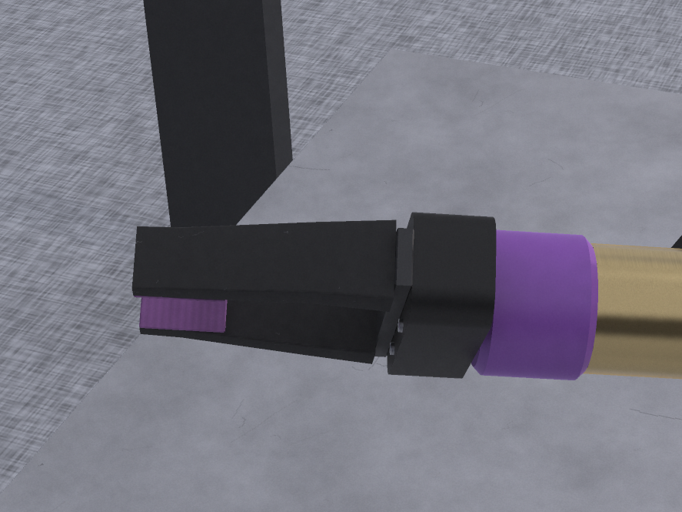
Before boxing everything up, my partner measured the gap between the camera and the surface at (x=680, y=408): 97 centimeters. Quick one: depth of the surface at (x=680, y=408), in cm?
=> 97
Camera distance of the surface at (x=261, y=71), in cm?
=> 206
